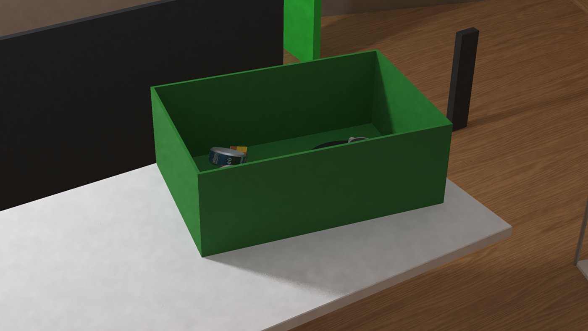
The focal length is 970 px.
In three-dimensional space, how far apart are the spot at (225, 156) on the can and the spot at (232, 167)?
0.21 metres.

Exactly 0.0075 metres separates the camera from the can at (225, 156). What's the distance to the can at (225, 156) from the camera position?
That 0.0075 metres doesn't fit this picture. I'd estimate 2.24 metres.

